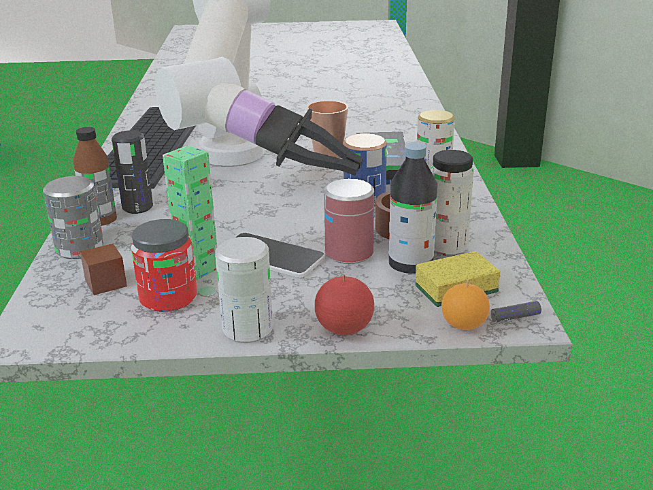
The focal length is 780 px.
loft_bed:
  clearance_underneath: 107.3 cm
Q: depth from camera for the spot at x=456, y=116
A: 398.2 cm.
